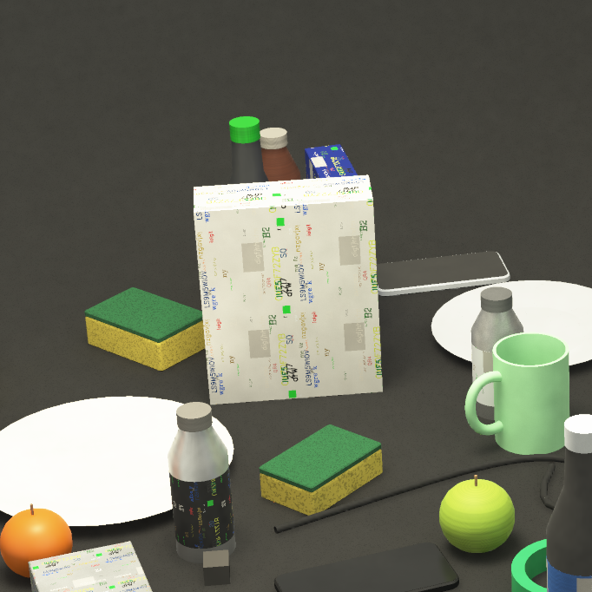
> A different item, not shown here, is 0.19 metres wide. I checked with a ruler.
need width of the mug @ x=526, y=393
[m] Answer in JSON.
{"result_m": 0.1}
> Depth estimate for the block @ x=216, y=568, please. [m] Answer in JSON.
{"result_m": 2.02}
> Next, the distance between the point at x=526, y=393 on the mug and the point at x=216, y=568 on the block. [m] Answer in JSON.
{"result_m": 0.34}
